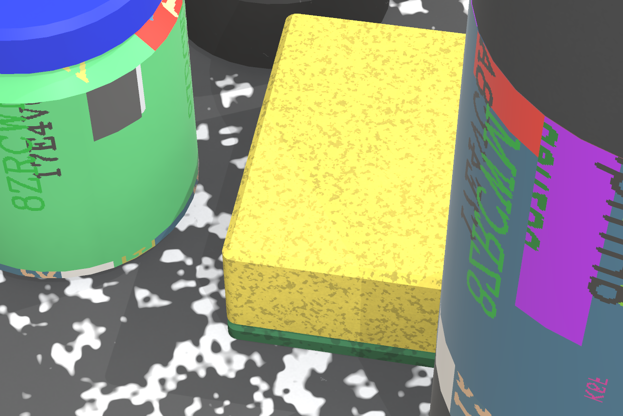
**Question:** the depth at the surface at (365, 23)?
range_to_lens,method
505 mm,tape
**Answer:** I'll go with the given 505 mm.

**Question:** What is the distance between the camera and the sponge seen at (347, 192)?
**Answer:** That's 459 mm.

